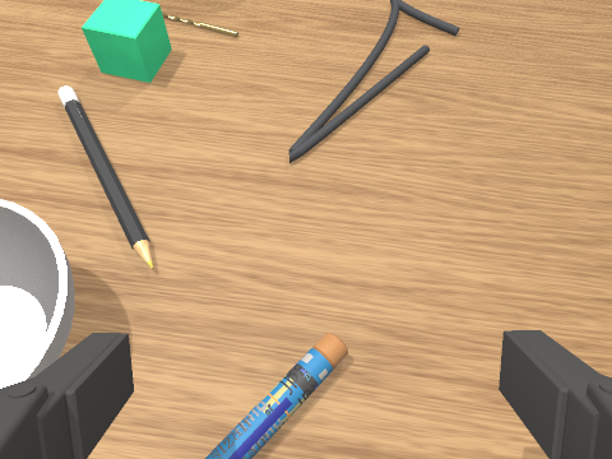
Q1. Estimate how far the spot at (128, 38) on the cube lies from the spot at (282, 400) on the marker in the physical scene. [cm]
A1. About 20.5 centimetres.

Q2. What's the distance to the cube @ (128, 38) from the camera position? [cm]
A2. About 24.9 centimetres.

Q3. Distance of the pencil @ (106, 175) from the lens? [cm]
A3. About 22.9 centimetres.

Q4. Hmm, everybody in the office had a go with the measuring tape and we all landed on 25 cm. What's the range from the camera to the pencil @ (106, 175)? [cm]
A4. 25 centimetres.

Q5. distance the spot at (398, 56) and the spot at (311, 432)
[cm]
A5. About 25.1 centimetres.

